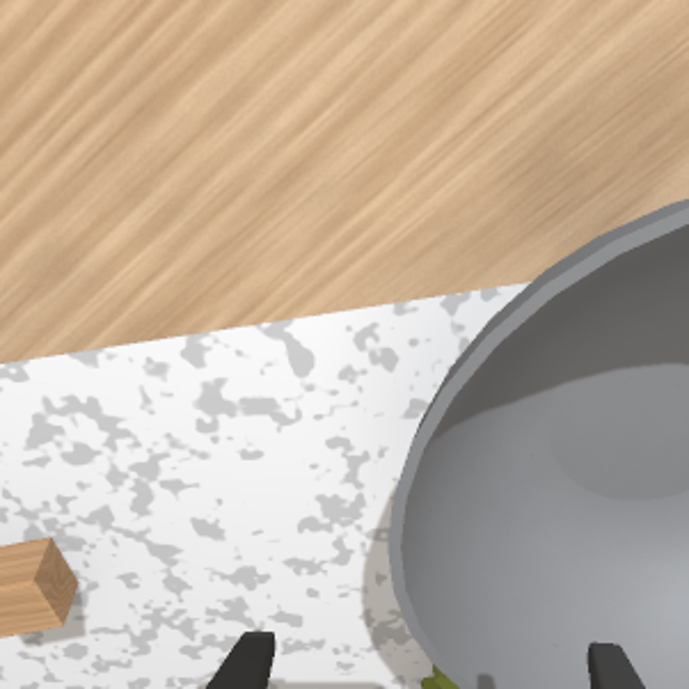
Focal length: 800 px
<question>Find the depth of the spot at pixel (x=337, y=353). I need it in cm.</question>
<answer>21.7</answer>
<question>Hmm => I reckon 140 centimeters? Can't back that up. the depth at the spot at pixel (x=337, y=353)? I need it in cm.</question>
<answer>21.7</answer>
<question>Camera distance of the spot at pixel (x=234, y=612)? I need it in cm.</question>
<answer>26.3</answer>
